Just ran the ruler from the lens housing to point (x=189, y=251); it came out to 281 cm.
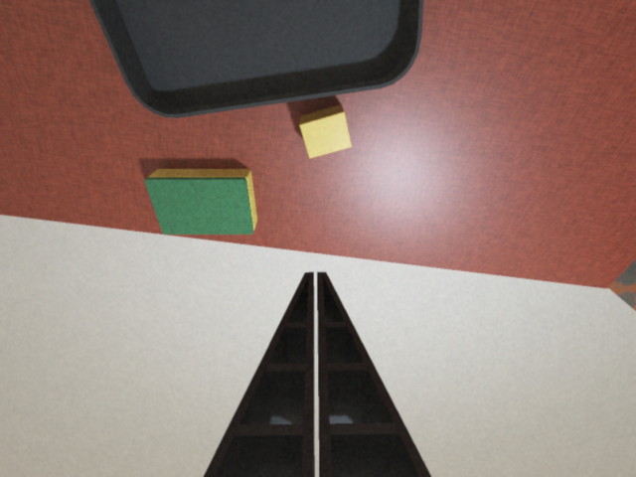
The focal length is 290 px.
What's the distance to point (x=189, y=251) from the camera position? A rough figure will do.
281 cm
